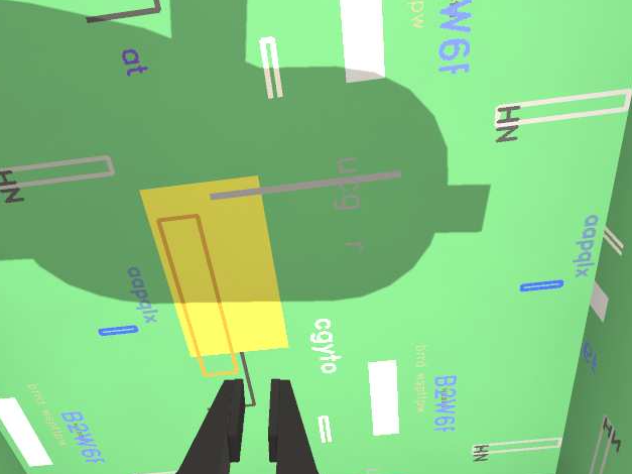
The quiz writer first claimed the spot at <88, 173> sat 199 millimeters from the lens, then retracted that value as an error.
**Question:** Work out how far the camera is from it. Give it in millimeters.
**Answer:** 169

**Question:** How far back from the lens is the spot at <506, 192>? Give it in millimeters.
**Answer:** 179

